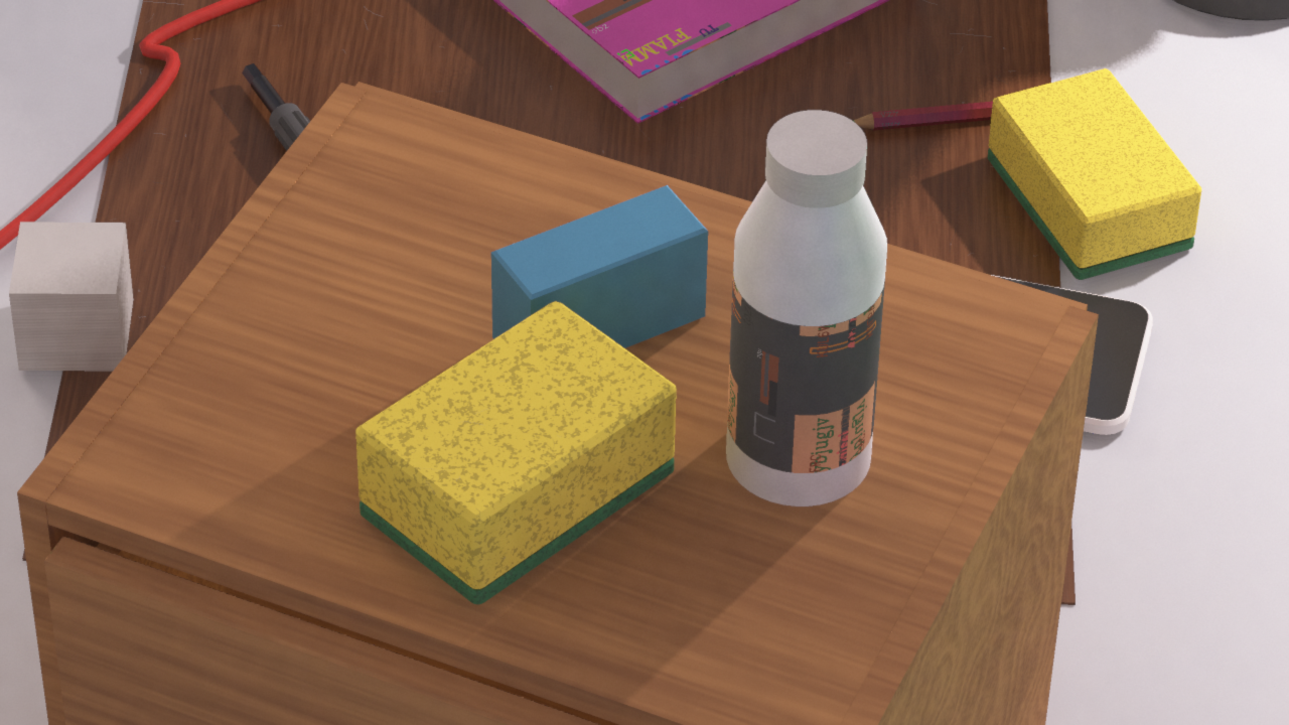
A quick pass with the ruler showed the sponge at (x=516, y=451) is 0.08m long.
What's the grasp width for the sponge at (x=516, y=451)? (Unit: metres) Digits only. 0.06
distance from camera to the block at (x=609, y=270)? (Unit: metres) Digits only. 1.06
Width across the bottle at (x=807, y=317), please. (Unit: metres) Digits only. 0.04
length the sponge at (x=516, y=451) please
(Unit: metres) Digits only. 0.08
